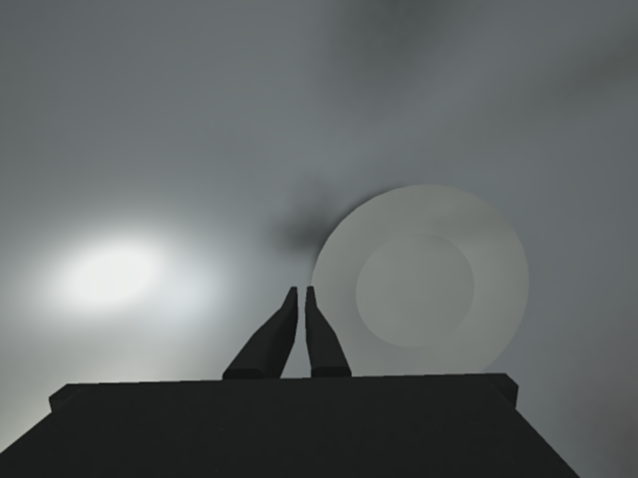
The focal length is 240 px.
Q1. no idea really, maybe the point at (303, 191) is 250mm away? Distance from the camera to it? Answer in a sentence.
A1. I'd estimate 216mm.

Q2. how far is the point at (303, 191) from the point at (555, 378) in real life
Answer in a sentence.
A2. They're about 323mm apart.

